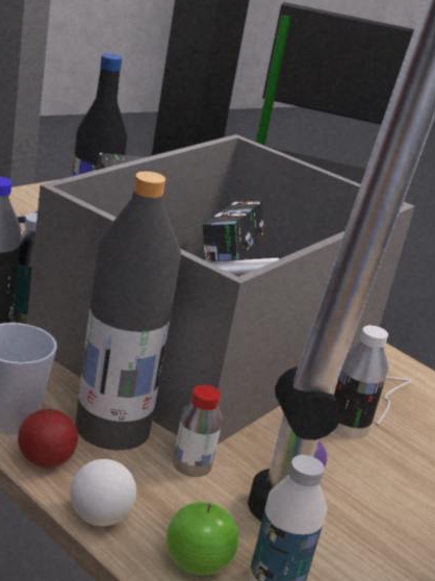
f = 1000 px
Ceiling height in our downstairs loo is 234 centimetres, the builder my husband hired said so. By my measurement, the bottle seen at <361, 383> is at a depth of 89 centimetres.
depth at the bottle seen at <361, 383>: 89 centimetres
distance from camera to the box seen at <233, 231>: 90 centimetres
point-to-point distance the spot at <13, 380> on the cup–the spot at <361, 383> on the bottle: 31 centimetres
